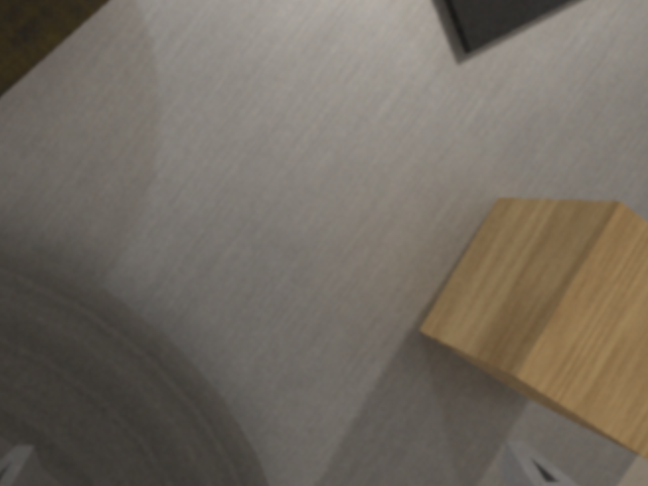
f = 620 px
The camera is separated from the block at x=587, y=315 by 6.2 in.
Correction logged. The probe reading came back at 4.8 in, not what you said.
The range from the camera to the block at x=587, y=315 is 4.8 in.
